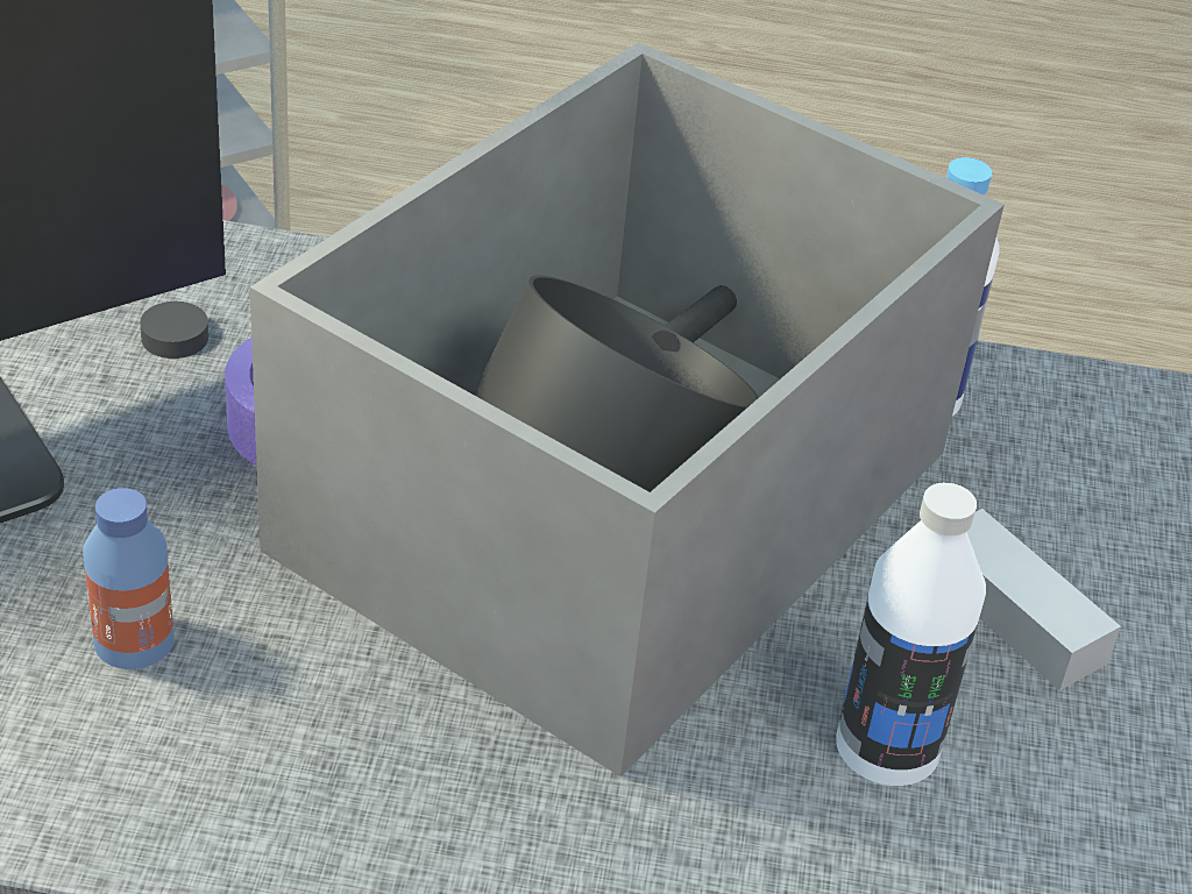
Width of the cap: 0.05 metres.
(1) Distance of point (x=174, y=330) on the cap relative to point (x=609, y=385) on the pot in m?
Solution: 0.43
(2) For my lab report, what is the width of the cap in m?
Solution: 0.05
